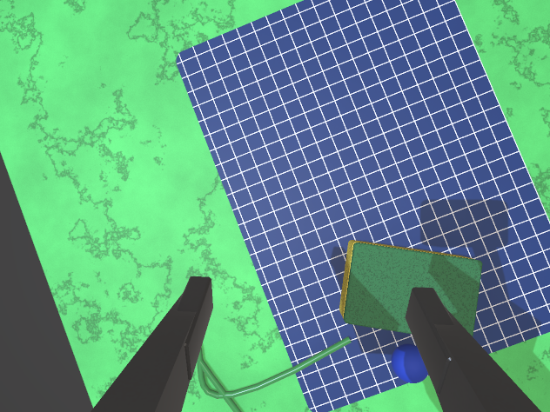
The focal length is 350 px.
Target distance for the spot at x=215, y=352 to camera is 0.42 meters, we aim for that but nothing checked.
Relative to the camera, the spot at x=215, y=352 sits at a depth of 0.31 meters.
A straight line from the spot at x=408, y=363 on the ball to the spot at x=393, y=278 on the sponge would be 0.07 meters long.
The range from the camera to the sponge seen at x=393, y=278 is 0.27 meters.
